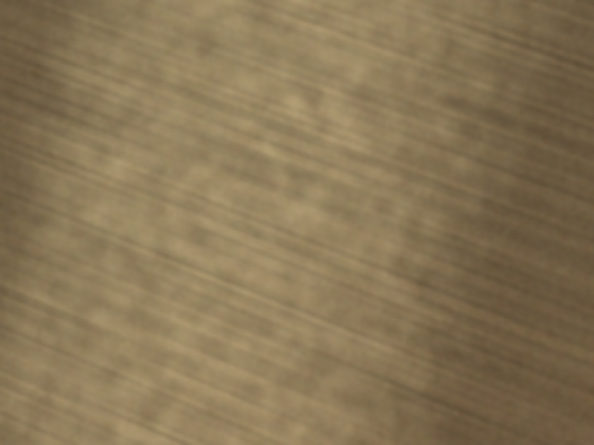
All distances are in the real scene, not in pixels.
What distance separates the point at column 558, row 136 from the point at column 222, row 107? Close to 2.3 cm.
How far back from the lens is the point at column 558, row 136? 19.5 cm or so.
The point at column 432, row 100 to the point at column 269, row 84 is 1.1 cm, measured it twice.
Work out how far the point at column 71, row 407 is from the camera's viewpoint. Depth: 21.1 cm.
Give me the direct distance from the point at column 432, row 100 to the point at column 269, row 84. I get 1.1 cm.
